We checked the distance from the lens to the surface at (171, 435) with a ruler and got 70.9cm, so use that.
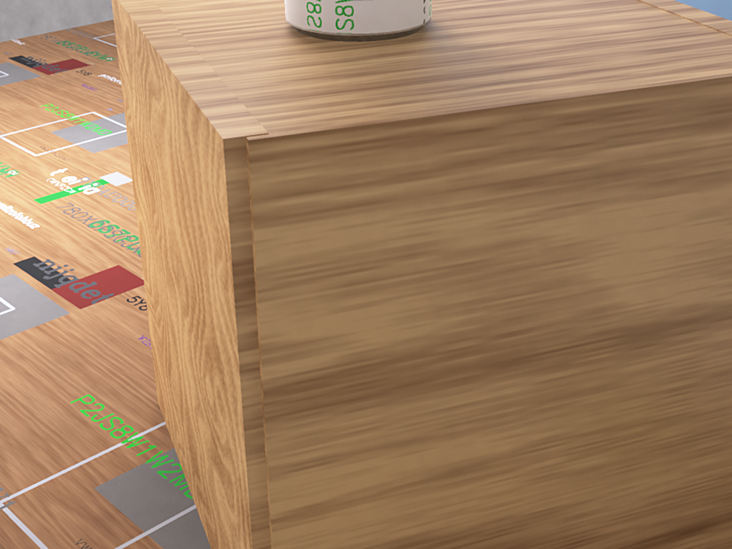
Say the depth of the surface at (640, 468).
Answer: The distance between the lens and the surface at (640, 468) is 55.1cm.
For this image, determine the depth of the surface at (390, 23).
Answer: The scene depth at the surface at (390, 23) is 51.2cm.
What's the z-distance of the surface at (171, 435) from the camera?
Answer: The surface at (171, 435) is at a depth of 70.9cm.
